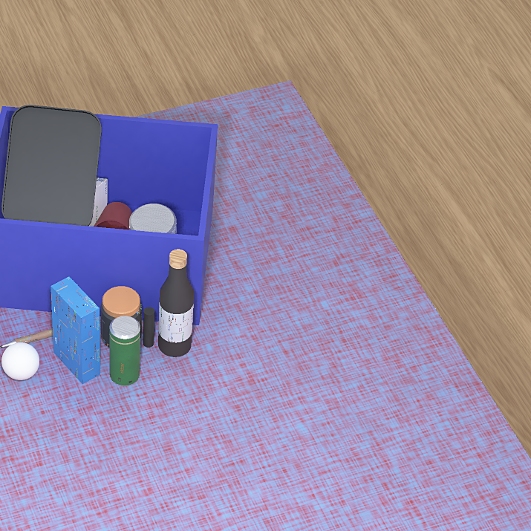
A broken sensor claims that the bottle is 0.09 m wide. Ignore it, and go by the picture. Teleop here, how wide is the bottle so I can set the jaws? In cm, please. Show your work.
Depth ≈ 298.8 cm
Endpoints: (159, 302), (193, 303)
Size in the image = sqrt((193 - 159)^2 + (303 - 302)^2) = 34 px
Focal length ≈ 1720 px
True size = depth * size in the image / focal length = 298.8 * 34 / 1720 = 5.9 cm
